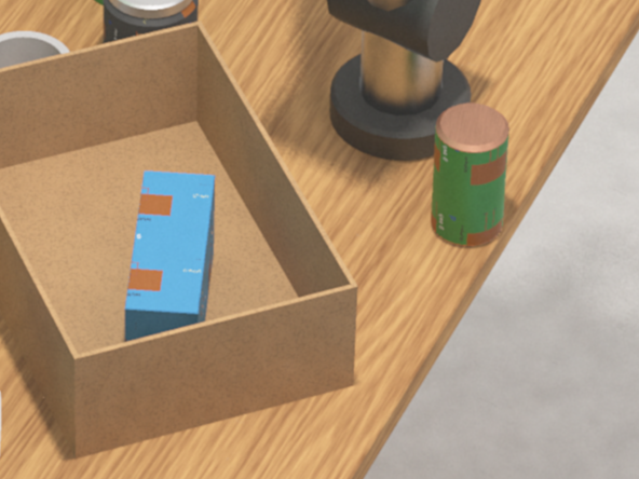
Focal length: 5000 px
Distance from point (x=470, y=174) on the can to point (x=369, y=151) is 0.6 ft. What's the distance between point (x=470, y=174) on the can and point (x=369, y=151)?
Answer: 0.6 ft
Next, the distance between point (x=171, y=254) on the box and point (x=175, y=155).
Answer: around 0.9 ft
